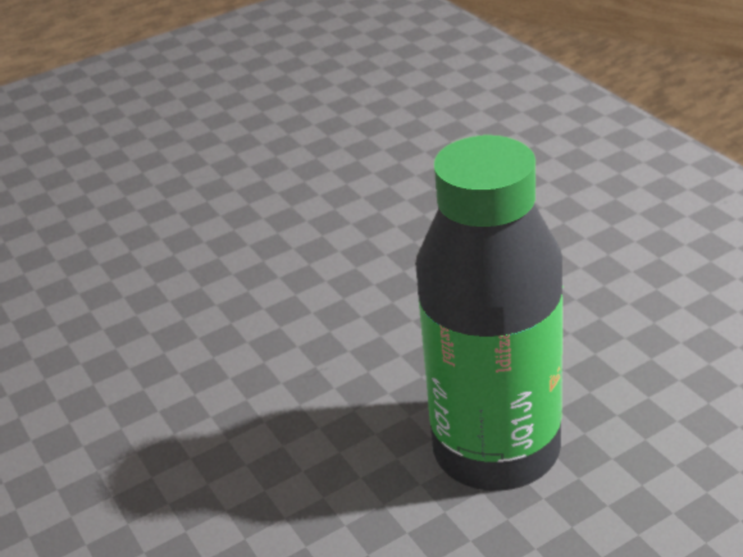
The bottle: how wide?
Approximately 4.5 cm.
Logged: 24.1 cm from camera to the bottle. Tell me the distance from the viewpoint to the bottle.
24.1 cm.
